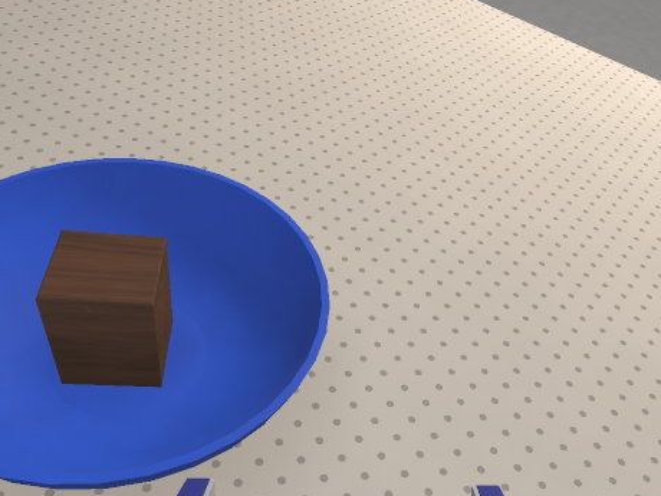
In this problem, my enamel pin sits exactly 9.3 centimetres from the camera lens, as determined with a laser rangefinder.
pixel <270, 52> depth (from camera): 46.3 centimetres.
